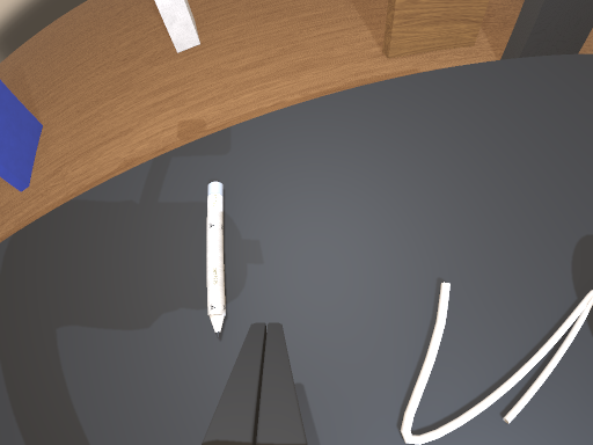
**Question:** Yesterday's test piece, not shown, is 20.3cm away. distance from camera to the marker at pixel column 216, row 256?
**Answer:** 19.9cm.

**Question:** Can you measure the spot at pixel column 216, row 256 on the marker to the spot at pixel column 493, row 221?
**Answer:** 20.9cm.

